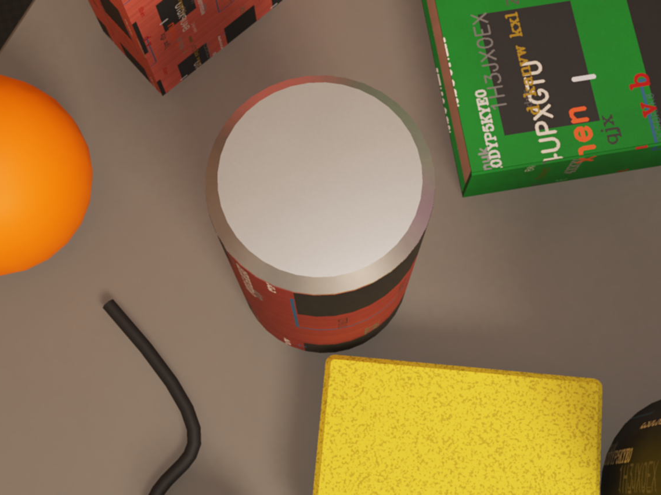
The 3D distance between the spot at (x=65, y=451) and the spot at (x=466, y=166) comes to 7.6 inches.
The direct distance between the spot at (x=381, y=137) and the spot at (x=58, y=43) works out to 7.9 inches.
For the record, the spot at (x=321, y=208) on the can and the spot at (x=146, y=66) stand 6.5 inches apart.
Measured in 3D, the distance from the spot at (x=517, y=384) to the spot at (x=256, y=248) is 5.8 inches.
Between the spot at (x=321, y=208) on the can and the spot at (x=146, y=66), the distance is 6.5 inches.
